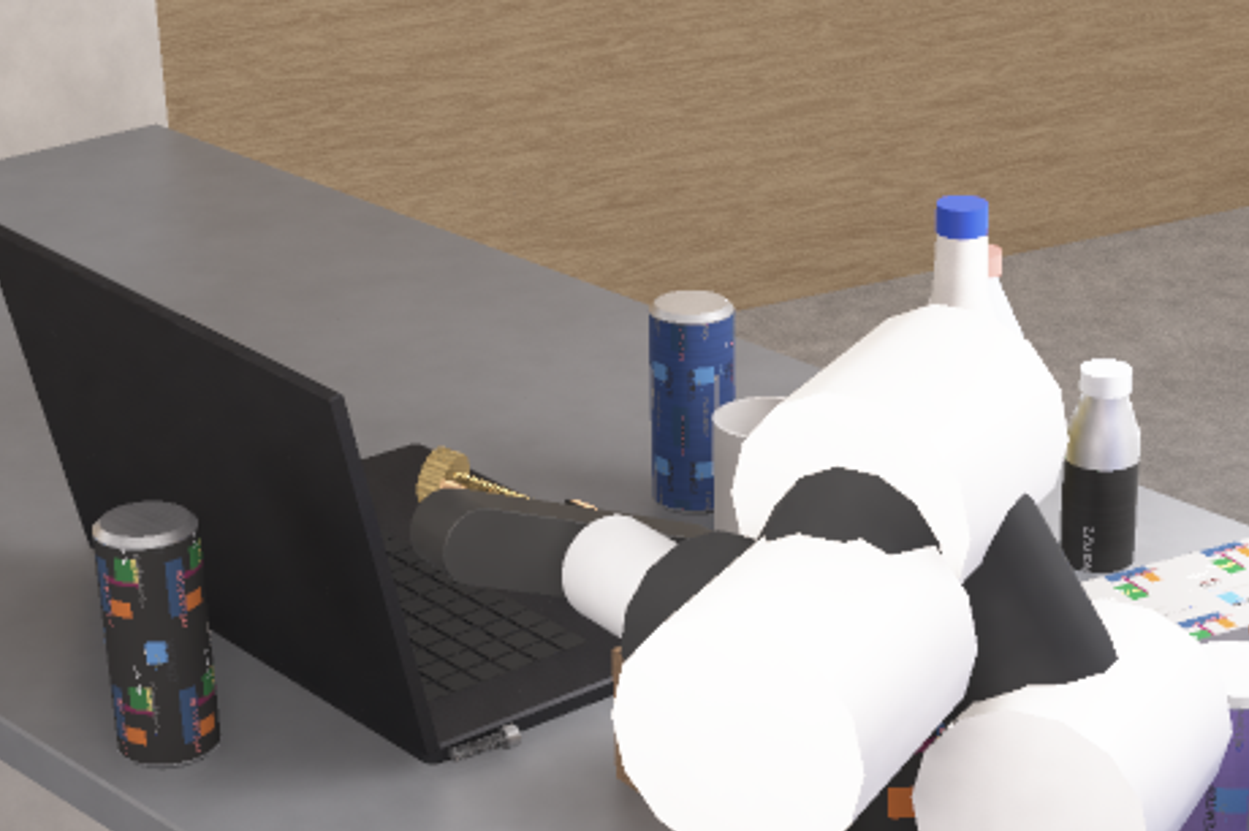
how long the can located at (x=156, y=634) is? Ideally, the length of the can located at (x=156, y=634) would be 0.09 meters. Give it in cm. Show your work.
Distance ≈ 147.6 cm
Edge pixels: (142, 502), (171, 767)
Apparent size = √((171 − 142)² + (767 − 502)²) = 267 px
Focal length ≈ 2850 px
Physical size = distance × apparent size / focal length = 147.6 × 267 / 2850 = 13.8 cm
